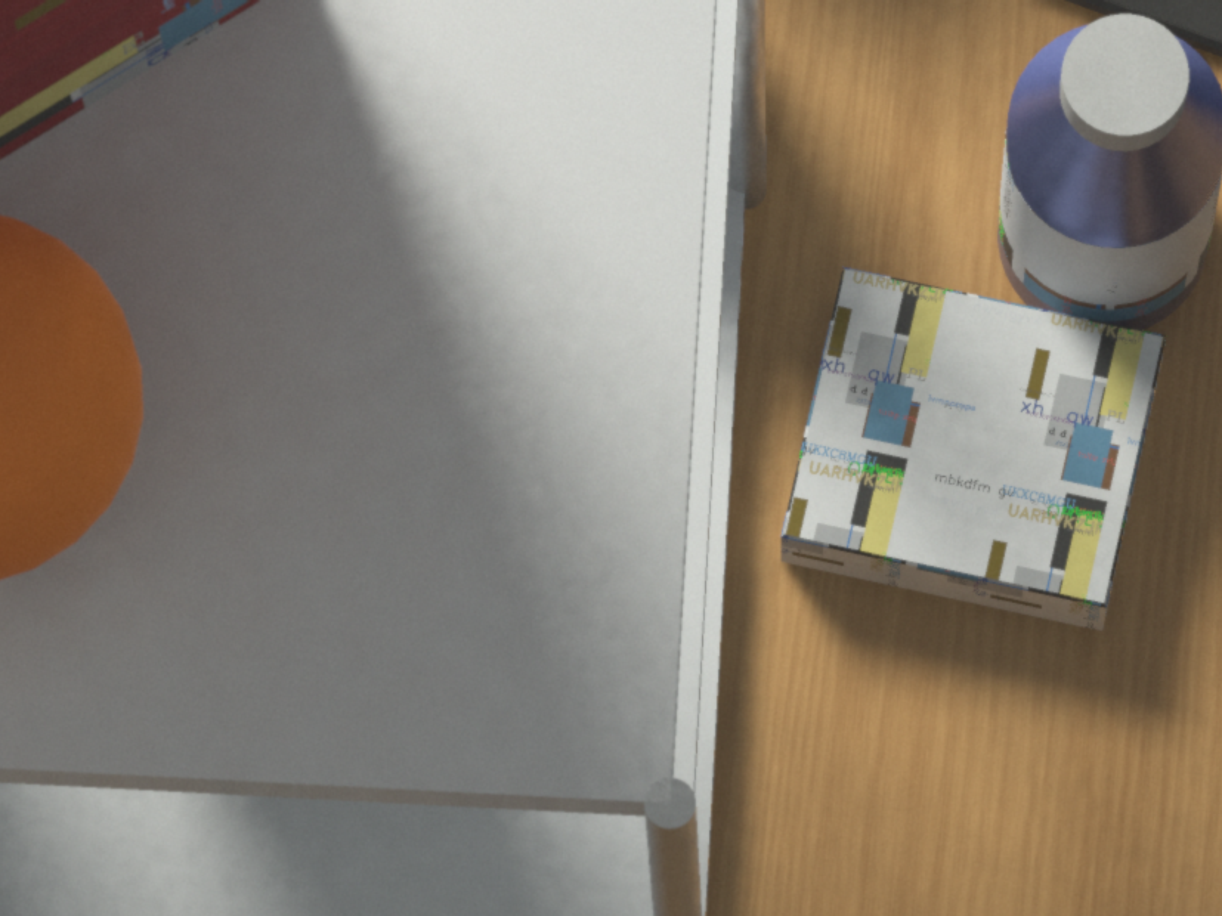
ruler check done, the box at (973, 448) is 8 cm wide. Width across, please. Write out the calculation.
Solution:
Actual size = 8.0 cm (as stated)
Answer: 8.0 cm
